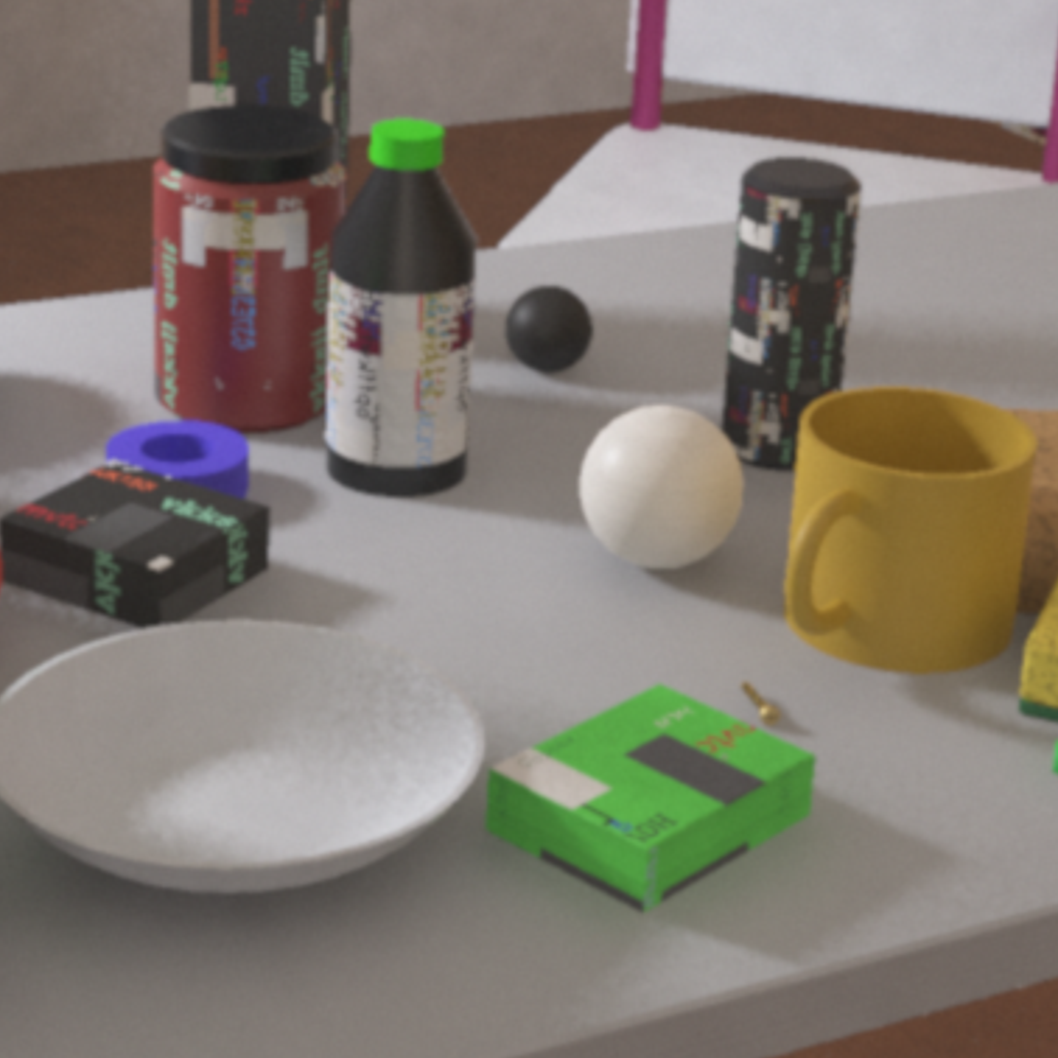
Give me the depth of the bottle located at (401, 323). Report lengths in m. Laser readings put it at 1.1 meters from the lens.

1.1

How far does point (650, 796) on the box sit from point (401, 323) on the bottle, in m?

0.3

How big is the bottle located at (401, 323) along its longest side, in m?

0.16

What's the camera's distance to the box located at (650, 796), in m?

0.87

